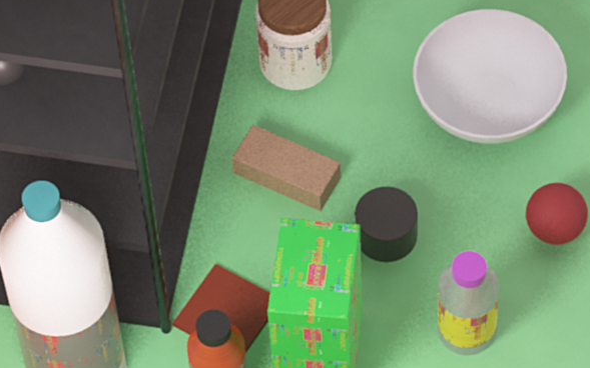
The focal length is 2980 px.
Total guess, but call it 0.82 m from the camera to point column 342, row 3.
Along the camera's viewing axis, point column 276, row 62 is 2.76 m out.
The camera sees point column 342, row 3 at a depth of 2.85 m.
